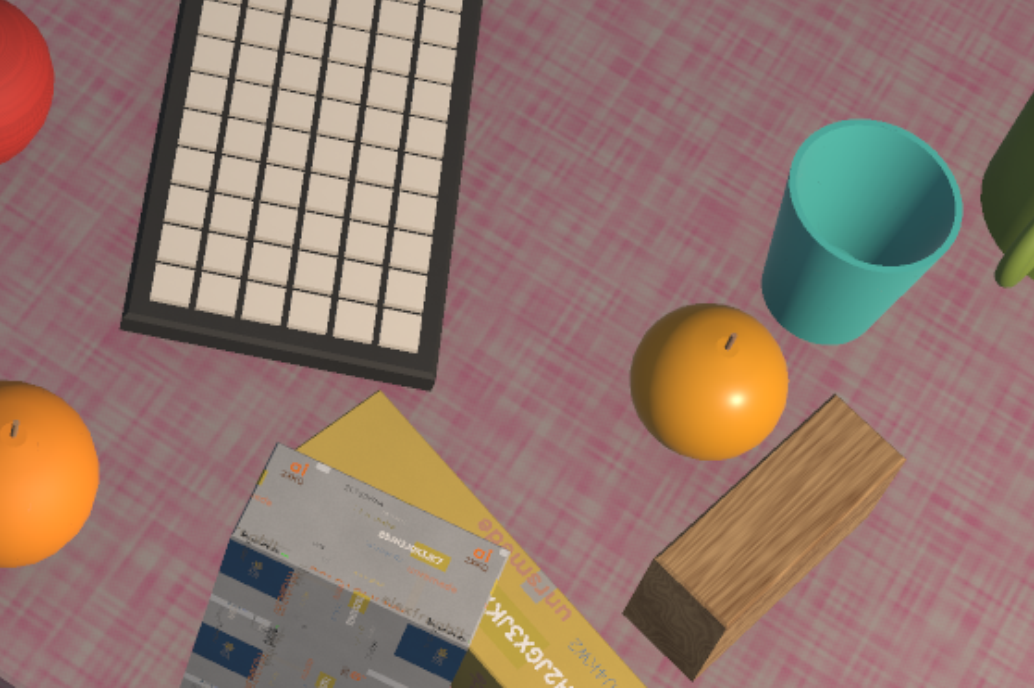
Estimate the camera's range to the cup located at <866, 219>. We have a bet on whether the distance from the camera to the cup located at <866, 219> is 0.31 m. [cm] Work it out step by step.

Physical span ≈ 9.5 cm
Opposite edges: (767, 304), (926, 145)
Span in pixels = sqrt((926 - 767)^2 + (304 - 145)^2) = 225 px
Focal length ≈ 3510 px
Depth = focal length * physical span / span in pixels = 3510 * 9.5 / 225 = 148.2 cm
